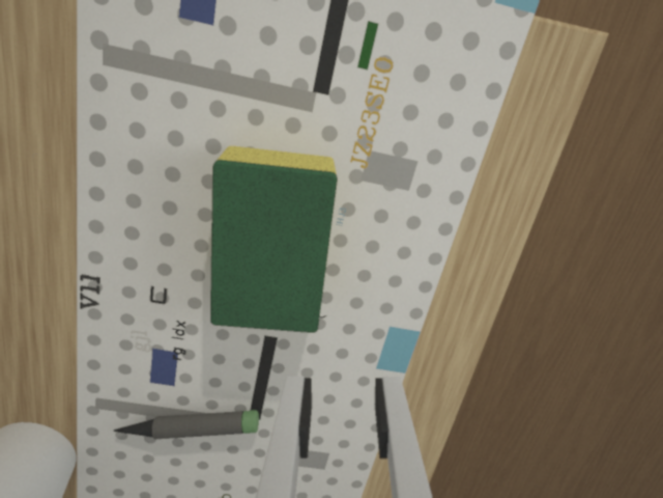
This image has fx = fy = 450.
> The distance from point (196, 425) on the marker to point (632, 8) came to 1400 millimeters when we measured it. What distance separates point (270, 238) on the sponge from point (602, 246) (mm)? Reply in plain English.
It comes to 1457 millimeters.
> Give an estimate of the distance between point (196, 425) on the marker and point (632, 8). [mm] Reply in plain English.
The answer is 1400 millimeters.
